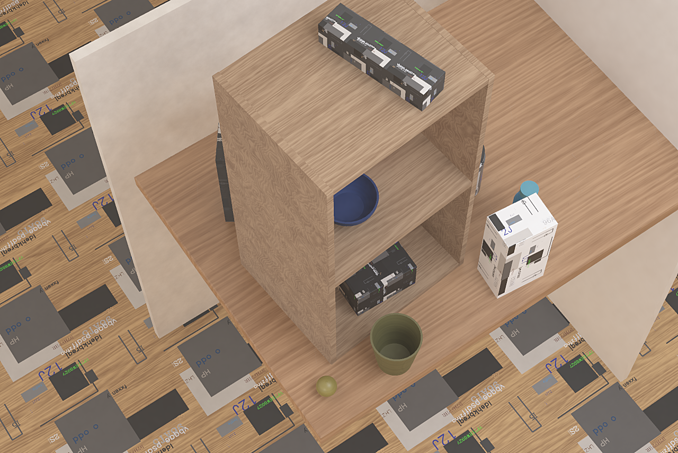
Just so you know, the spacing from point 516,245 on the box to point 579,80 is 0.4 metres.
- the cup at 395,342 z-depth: 1.7 metres
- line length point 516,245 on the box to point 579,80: 0.4 metres
